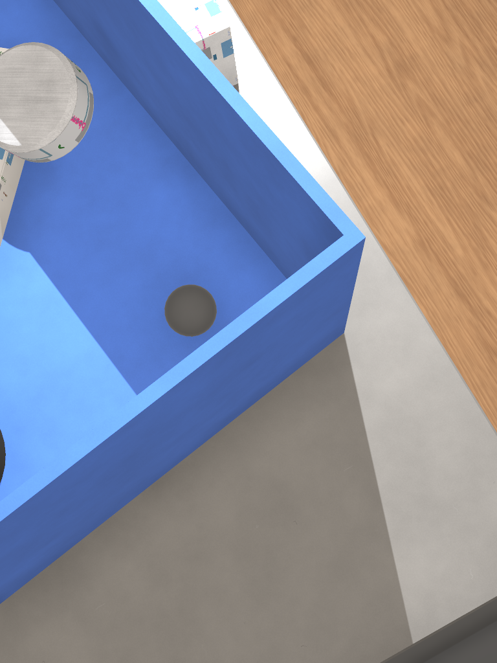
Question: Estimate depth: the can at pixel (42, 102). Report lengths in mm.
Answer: 586 mm or so.

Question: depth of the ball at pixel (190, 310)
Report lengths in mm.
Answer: 584 mm, roughly.

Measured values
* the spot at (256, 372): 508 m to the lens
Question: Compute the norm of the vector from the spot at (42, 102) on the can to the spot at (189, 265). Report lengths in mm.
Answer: It comes to 165 mm.

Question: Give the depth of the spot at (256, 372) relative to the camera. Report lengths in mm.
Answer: It looks closer to 508 mm, so I'd double-check that 508 m.

